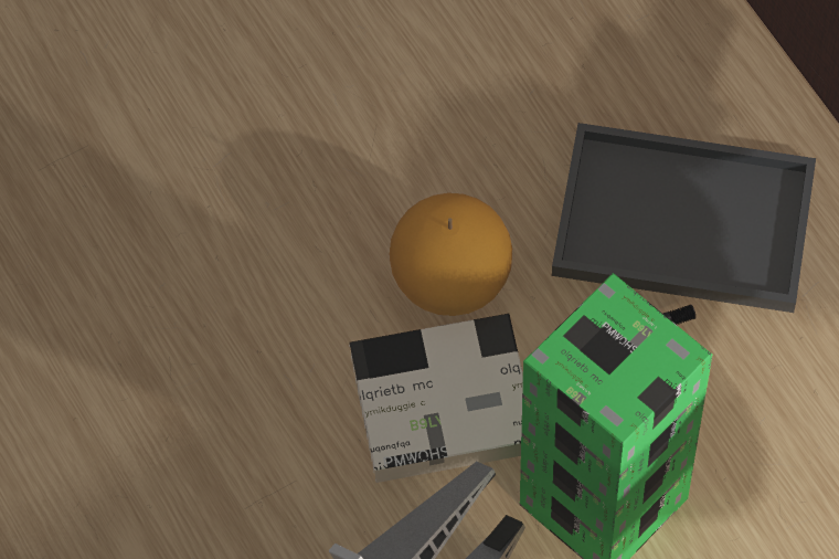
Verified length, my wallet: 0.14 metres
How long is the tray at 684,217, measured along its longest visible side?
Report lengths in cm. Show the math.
Distance from the camera ≈ 172.6 cm
Endpoints: (564, 199), (805, 235)
Apparent size = √((805 - 564)² + (235 - 199)²) = 244 px
Focal length ≈ 2780 px
Physical size = distance from the camera × apparent size / focal length = 172.6 × 244 / 2780 = 15.1 cm
